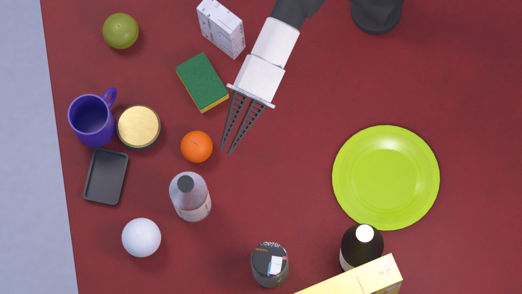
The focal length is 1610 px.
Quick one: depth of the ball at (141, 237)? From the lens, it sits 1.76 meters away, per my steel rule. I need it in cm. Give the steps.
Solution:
Depth ~ 176.0 cm (as stated)
There's nothing to calculate: the depth is 176.0 cm.
